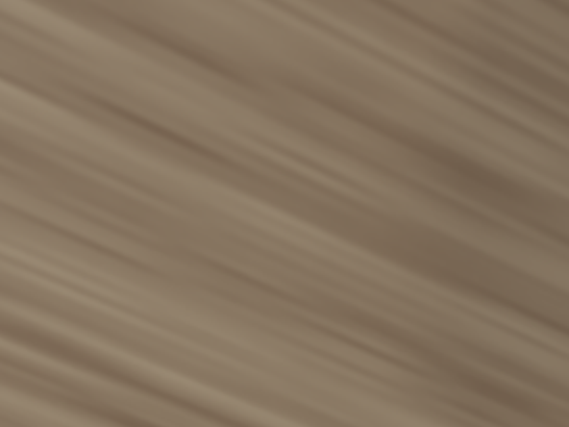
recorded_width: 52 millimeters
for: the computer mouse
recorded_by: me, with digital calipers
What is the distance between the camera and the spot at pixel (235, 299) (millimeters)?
266 millimeters
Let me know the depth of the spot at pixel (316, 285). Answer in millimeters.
264 millimeters
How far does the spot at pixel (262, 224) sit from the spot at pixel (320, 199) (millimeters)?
13 millimeters
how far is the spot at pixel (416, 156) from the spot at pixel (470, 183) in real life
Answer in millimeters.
13 millimeters
